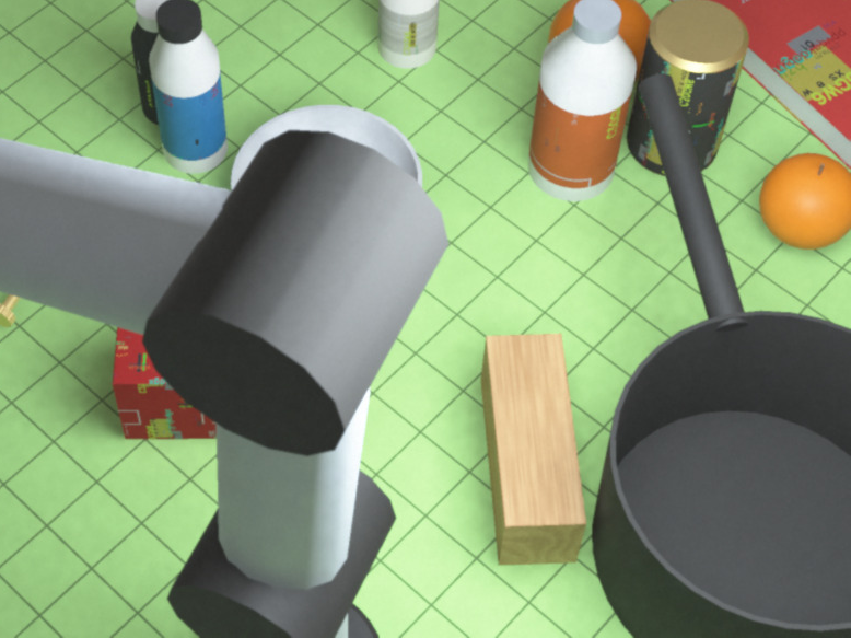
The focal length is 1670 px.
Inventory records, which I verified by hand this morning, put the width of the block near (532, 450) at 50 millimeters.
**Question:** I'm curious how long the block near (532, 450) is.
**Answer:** ~132 millimeters.

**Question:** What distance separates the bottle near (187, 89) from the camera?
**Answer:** ~1050 millimeters.

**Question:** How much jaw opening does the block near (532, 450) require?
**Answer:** 50 millimeters.

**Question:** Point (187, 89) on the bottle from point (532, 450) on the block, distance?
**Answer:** ~314 millimeters.

